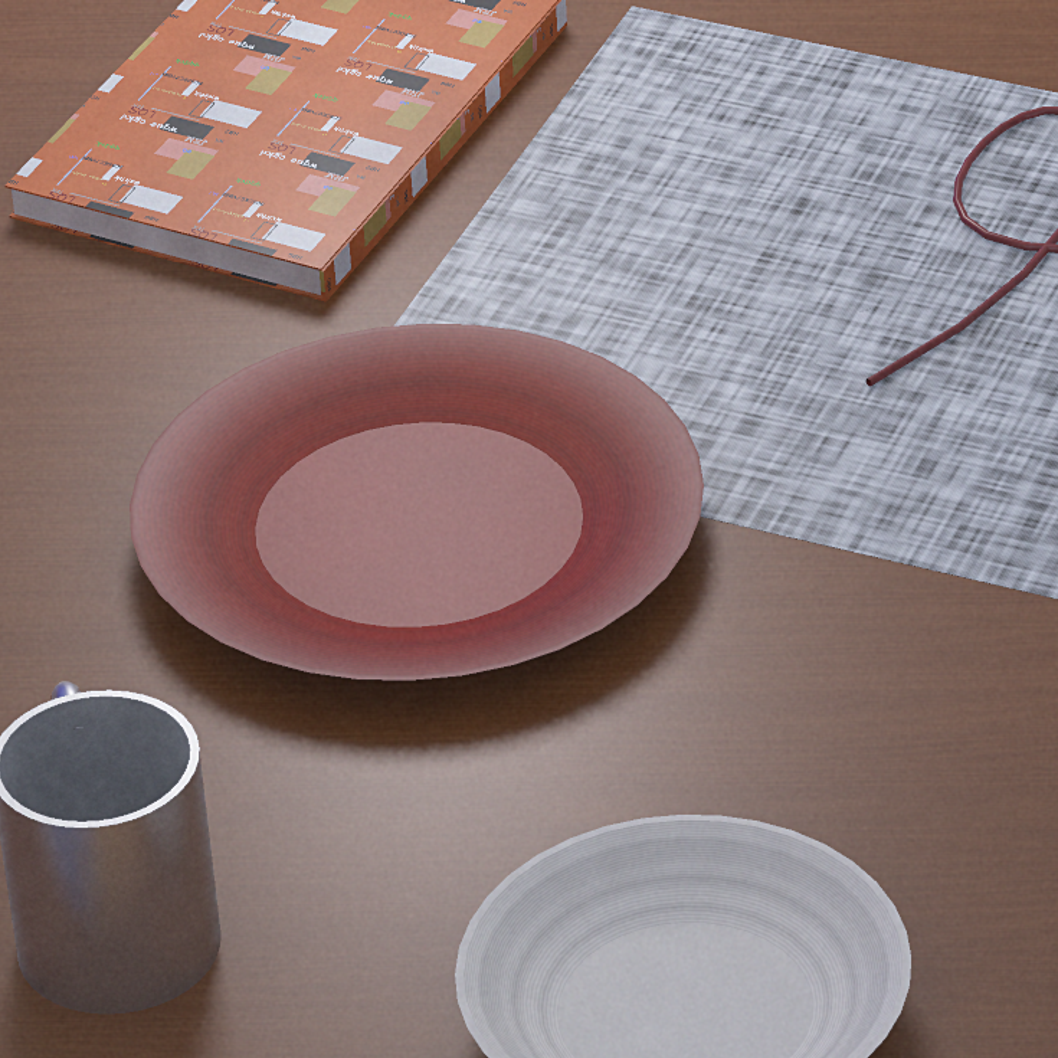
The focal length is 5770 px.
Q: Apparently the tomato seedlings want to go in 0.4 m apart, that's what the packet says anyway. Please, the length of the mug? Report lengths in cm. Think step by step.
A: Distance from the camera ≈ 202.7 cm
Endpoints: (86, 692), (126, 1012)
Span in pixels = √((126 − 86)² + (1012 − 692)²) = 322 px
Actual span = distance from the camera × span in pixels ÷ focal length = 202.7 × 322 ÷ 5770 = 11.3 cm
